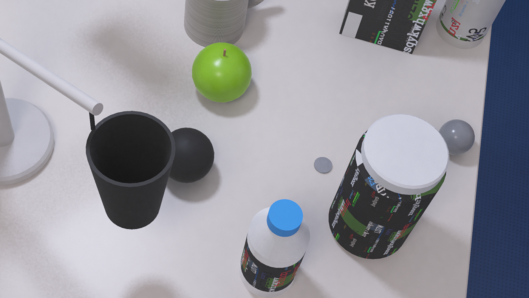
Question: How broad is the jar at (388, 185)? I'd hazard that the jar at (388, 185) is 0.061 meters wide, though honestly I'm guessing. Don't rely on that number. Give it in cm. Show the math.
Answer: Depth ≈ 72.6 cm
Edge pixels: (349, 162), (424, 210)
Apparent span = √((424 - 349)² + (210 - 162)²) = 89 px
Focal length ≈ 800 px
Real span = depth · apparent span / focal length = 72.6 · 89 / 800 = 8.1 cm
